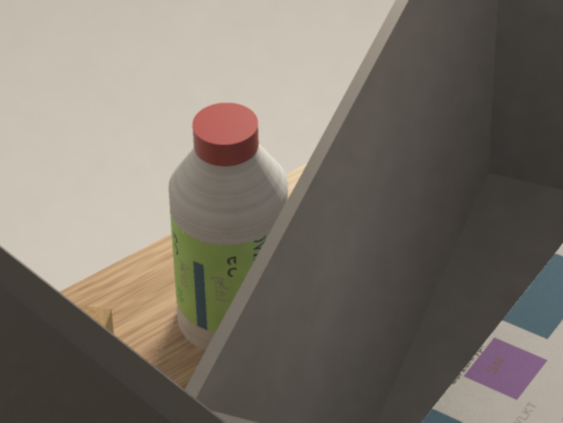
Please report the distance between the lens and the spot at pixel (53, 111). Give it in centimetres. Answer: 218.3
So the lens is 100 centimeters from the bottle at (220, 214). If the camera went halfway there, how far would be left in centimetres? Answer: 50
